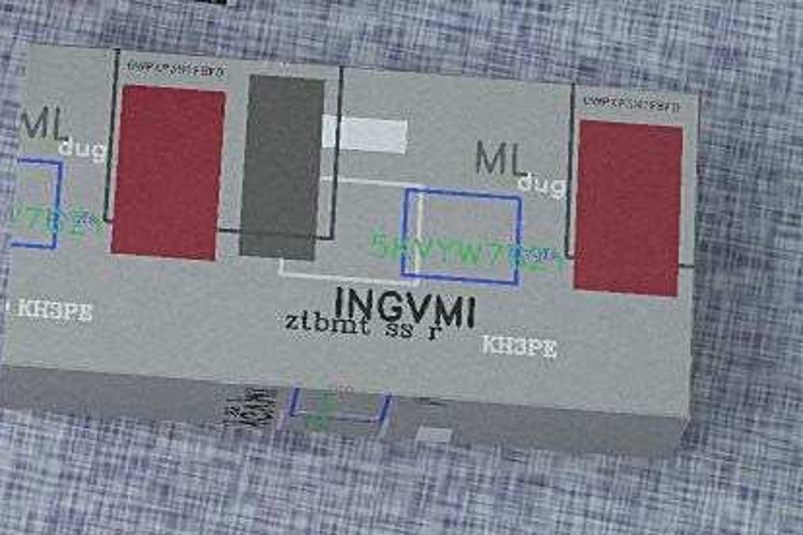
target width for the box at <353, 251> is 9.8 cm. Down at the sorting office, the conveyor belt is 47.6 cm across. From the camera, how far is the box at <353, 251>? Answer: Around 114.3 cm.
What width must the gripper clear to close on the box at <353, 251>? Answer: Around 9.7 cm.
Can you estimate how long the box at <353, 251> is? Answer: Around 17.9 cm.
